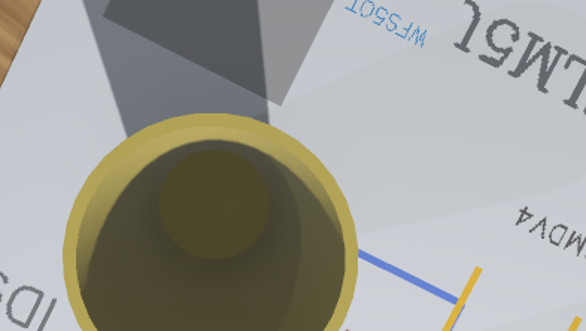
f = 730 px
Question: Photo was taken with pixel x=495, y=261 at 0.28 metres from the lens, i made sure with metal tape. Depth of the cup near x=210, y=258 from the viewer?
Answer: 0.265 metres

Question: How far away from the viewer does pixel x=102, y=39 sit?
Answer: 0.259 metres

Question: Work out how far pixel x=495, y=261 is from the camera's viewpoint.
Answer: 0.28 metres

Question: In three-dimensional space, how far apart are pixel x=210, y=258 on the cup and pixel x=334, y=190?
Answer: 0.113 metres

